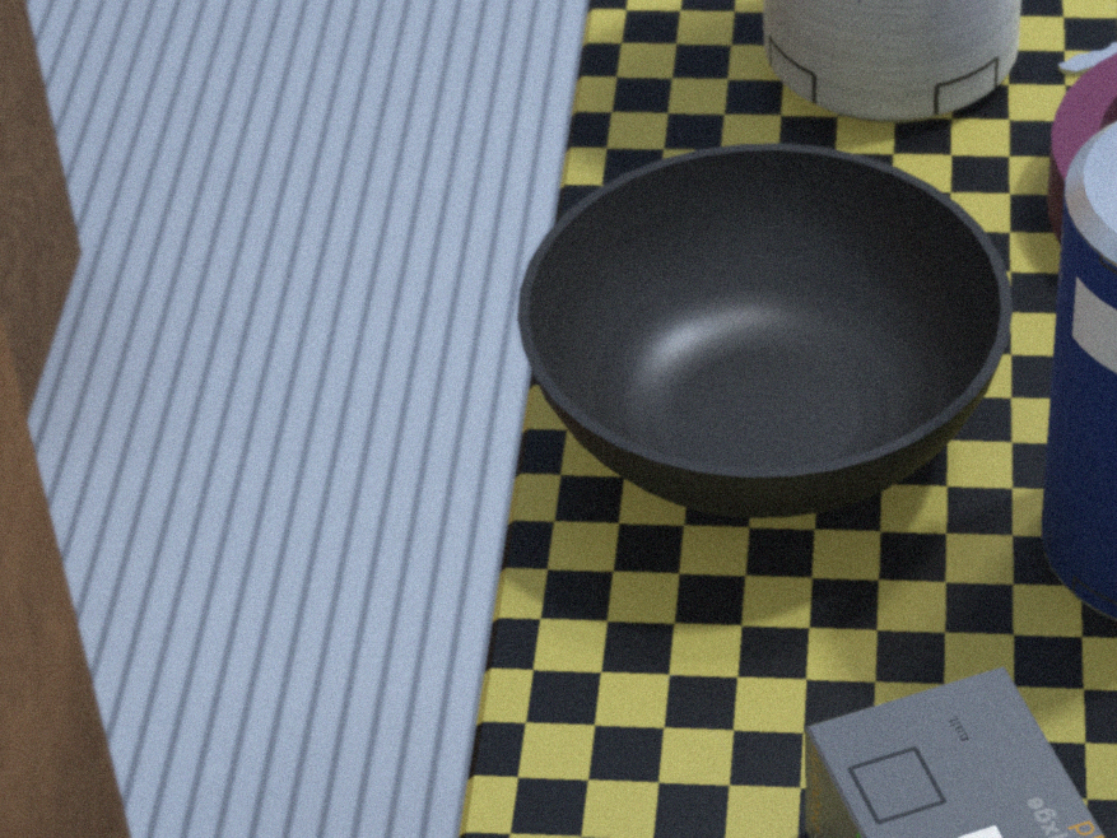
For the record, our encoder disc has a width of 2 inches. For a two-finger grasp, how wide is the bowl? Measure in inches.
Probably around 4.9 inches.
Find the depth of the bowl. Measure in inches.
I'd say 33.1 inches.
